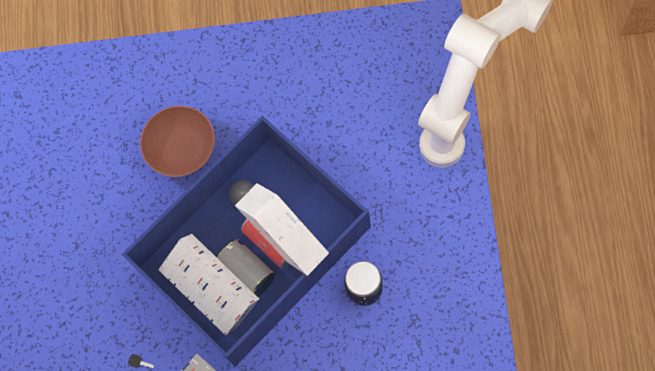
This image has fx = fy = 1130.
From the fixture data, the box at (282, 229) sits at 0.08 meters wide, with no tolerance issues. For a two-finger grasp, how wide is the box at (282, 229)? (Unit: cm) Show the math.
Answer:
Real size ≈ 8.0 cm (given)
So the width is 8.0 cm.
